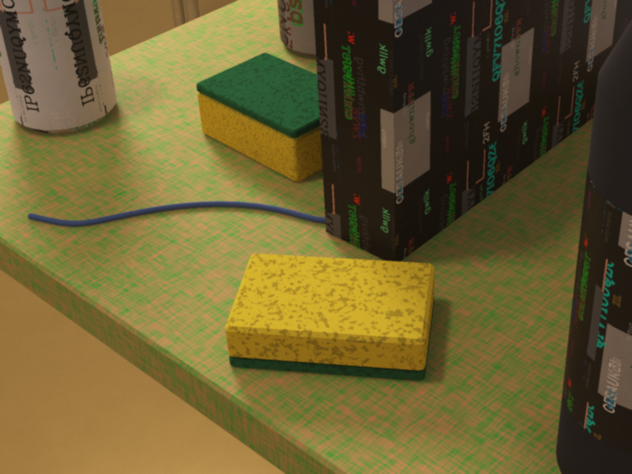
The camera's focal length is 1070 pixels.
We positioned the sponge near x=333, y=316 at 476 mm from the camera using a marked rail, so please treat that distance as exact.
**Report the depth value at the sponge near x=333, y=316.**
476 mm

